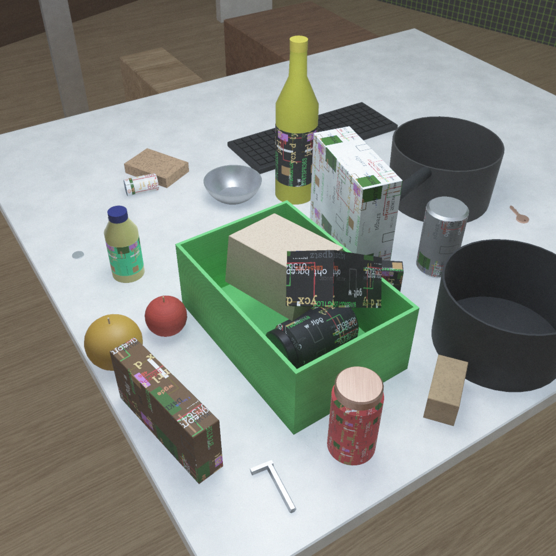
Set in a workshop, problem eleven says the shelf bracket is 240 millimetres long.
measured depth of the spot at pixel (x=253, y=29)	2141 millimetres.
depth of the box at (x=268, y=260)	903 millimetres.
